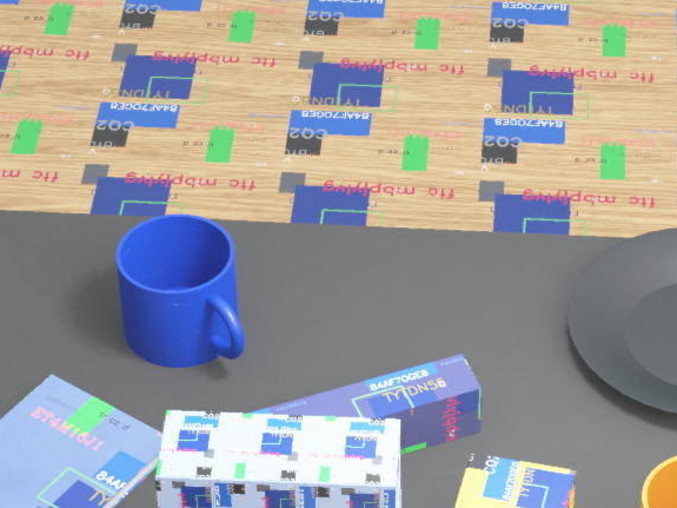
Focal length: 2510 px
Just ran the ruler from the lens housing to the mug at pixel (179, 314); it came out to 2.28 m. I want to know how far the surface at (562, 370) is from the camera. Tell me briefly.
2.31 m.
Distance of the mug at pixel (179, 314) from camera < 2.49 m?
yep
